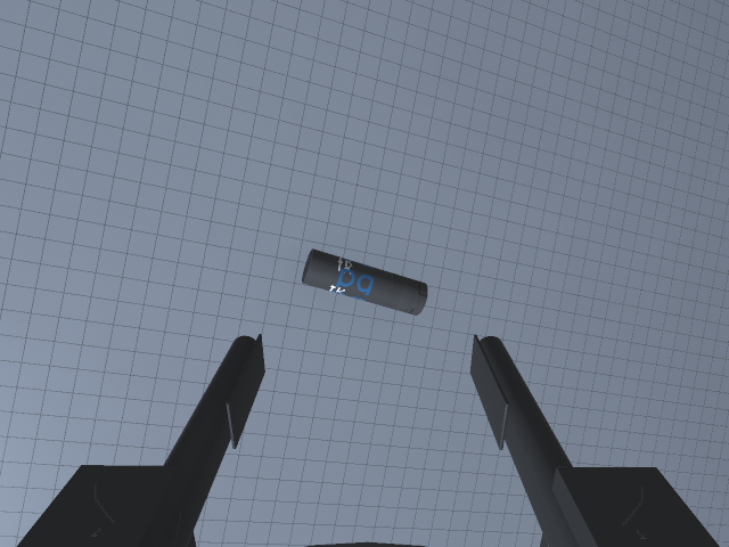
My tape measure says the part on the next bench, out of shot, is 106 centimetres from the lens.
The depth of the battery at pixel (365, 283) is 17 centimetres.
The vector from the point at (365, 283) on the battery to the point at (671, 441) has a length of 19 centimetres.
